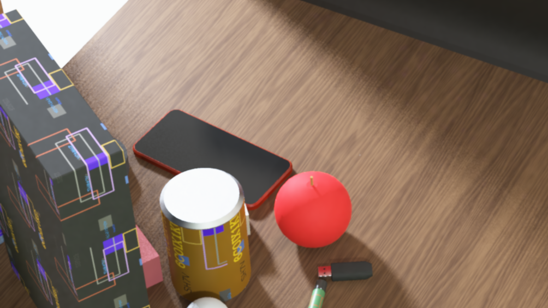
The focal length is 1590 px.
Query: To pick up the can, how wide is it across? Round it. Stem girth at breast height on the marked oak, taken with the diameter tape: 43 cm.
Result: 7 cm
